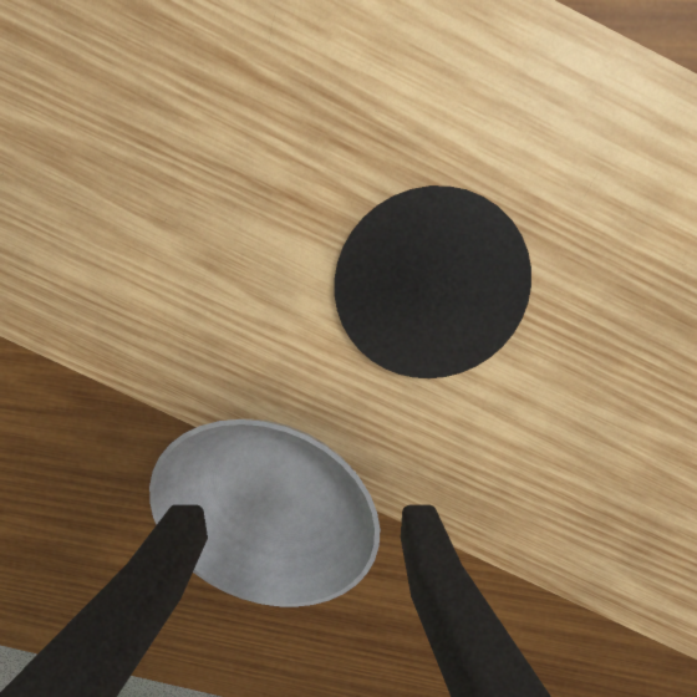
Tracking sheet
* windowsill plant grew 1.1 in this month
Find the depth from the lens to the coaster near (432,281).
7 in

